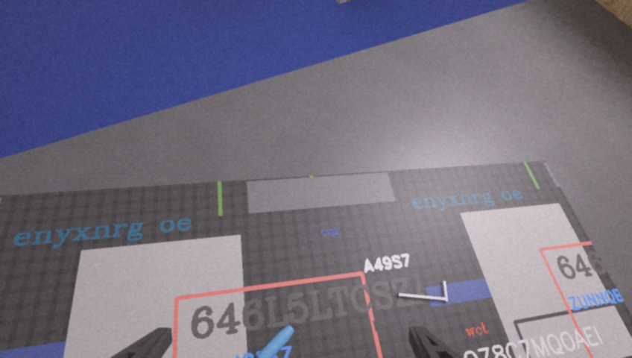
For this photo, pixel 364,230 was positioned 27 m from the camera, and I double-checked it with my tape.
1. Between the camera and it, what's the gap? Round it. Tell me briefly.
About 27 cm, going by the photo. Is 27 m a typo?
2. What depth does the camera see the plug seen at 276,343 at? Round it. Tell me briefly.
Roughly 21 cm from the viewpoint.
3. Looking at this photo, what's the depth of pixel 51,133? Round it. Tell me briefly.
Roughly 115 cm from the viewpoint.
